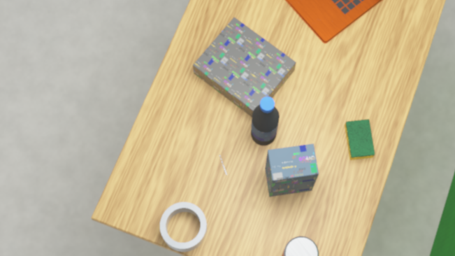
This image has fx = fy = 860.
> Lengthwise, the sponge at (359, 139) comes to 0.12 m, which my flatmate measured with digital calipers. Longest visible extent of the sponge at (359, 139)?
0.12 m
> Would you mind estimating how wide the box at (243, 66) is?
About 0.26 m
